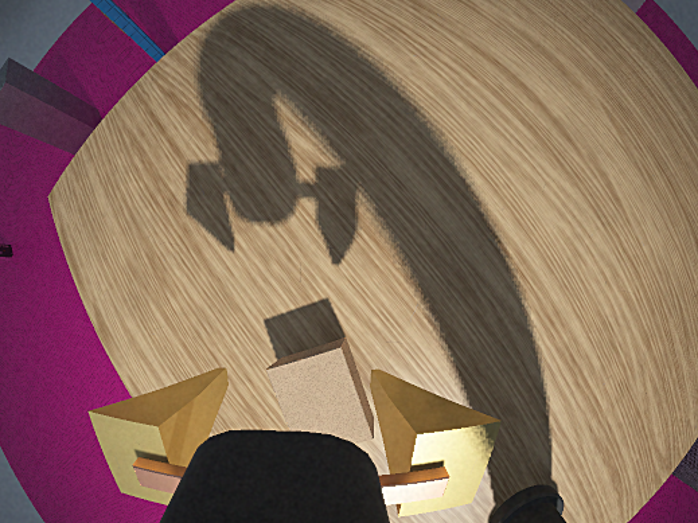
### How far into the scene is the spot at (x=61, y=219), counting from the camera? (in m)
Estimated at 0.304 m.

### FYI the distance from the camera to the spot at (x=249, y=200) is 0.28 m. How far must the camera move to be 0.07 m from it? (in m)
It works out to 0.21 m.

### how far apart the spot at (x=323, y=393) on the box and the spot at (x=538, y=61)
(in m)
I get 0.429 m.

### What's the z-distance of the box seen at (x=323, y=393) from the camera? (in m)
It's 0.215 m away.

